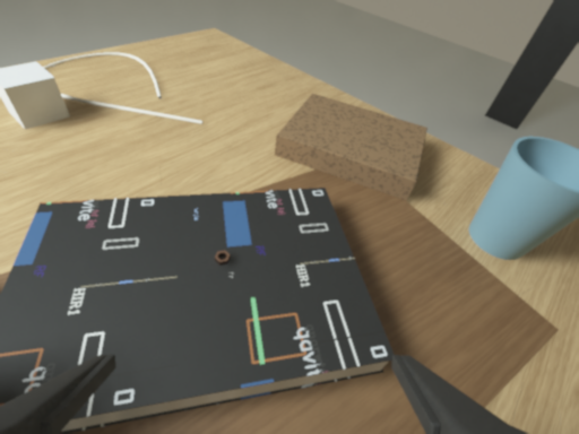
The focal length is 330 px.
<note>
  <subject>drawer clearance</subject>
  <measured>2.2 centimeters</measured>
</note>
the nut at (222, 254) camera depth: 24.7 centimeters
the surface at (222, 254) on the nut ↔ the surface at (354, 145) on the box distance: 20.7 centimeters
